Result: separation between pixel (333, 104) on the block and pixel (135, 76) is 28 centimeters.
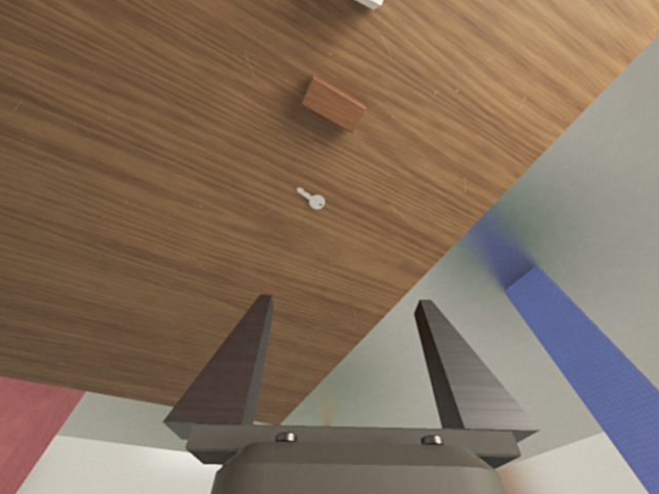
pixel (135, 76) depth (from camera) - 38 centimeters.
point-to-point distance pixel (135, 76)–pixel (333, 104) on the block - 28 centimeters.
